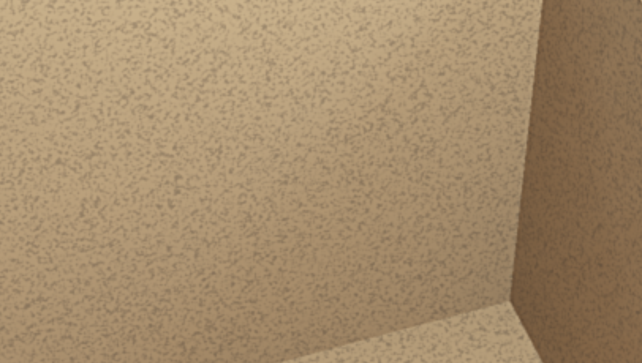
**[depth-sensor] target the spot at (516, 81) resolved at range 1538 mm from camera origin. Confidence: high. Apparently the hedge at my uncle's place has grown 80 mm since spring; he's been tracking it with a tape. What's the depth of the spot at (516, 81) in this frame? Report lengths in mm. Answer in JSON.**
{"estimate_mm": 1538}

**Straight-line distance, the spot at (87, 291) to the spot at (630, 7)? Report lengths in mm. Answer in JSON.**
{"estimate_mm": 310}

